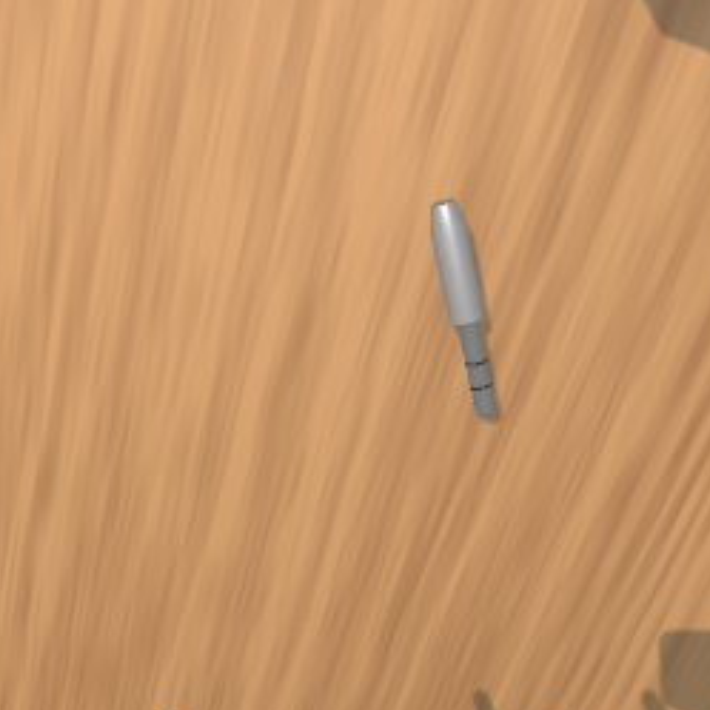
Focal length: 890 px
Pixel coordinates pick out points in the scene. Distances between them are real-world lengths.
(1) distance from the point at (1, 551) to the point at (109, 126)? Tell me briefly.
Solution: 141 millimeters or so.
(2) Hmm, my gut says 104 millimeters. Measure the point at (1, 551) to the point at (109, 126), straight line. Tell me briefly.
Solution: Approximately 141 millimeters.
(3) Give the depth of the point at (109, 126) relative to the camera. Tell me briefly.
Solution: Maybe 245 millimeters.
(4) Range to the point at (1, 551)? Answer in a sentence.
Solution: I'd estimate 286 millimeters.
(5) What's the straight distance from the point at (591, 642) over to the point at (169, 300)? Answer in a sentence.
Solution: My estimate is 181 millimeters.
